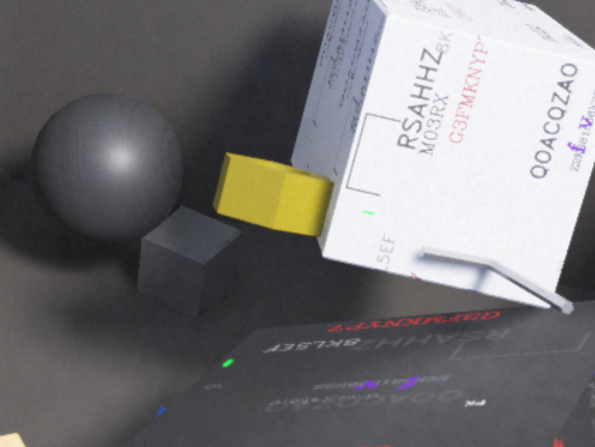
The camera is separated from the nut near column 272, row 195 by 59 centimeters.
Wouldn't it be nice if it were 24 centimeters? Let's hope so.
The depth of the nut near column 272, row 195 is 59 centimeters.
